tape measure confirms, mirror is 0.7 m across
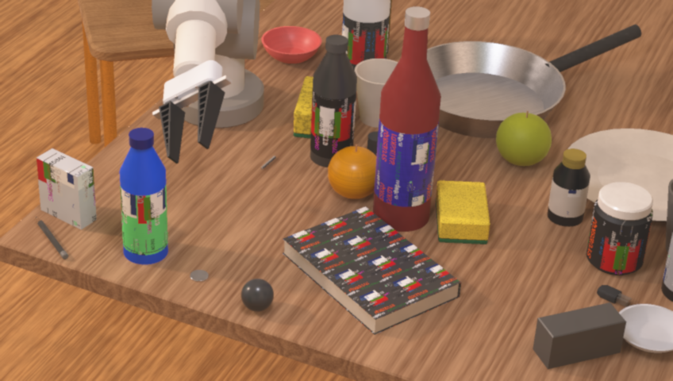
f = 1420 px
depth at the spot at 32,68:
3.7 m
